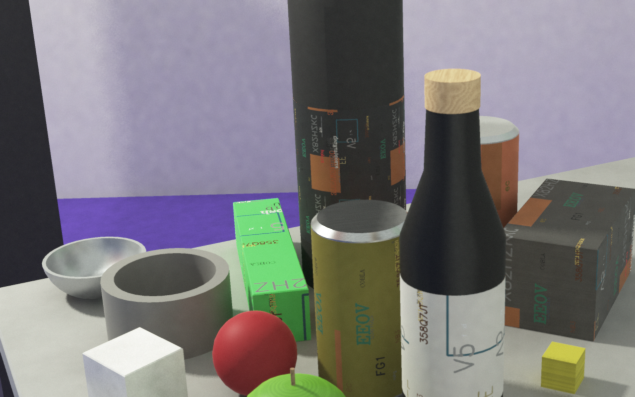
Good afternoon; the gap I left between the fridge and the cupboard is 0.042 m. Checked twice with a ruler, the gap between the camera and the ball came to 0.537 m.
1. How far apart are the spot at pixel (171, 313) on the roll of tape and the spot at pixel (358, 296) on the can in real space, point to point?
I get 0.125 m.
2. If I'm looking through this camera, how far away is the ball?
That's 0.537 m.
